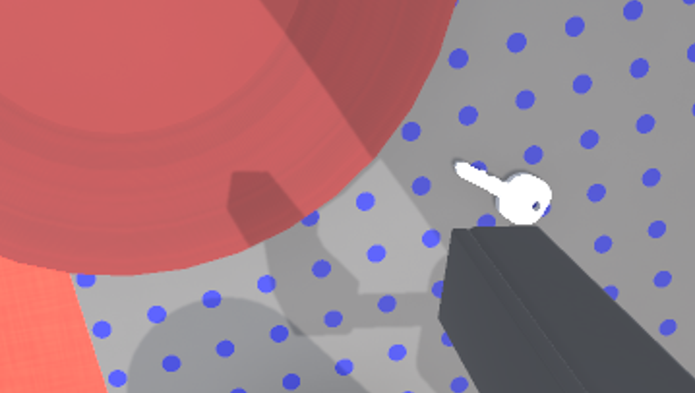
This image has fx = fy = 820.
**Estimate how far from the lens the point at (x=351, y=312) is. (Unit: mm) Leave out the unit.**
356

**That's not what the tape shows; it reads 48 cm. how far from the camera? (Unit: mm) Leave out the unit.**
480

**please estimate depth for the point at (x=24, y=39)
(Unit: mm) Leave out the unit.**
379

